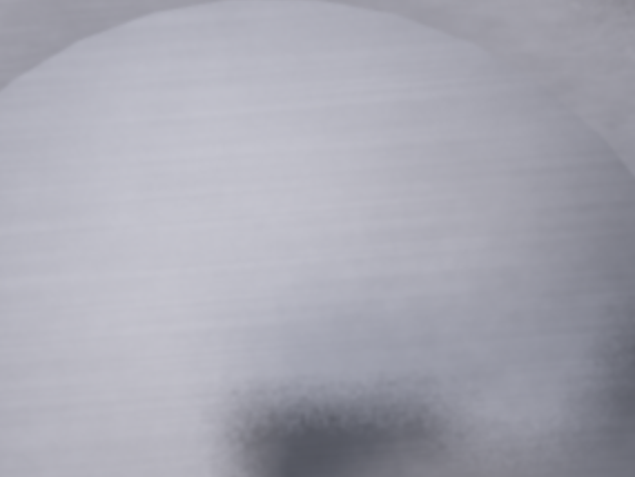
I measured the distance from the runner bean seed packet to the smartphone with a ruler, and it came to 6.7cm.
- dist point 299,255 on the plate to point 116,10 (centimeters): 4.1
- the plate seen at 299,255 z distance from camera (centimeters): 14.2
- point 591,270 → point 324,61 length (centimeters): 4.7
